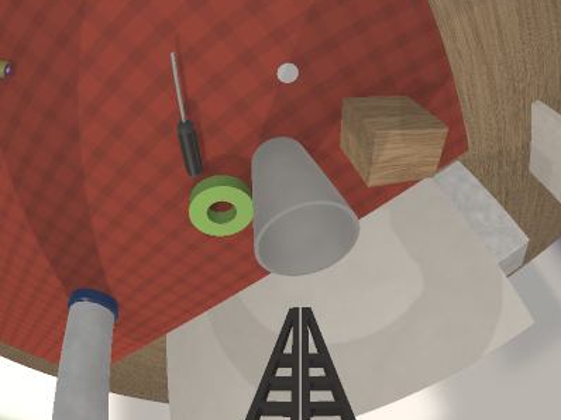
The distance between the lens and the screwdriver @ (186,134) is 24 cm.
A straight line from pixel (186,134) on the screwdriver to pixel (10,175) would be 21.8 cm long.
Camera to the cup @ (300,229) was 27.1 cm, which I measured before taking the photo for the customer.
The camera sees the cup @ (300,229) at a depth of 27.1 cm.
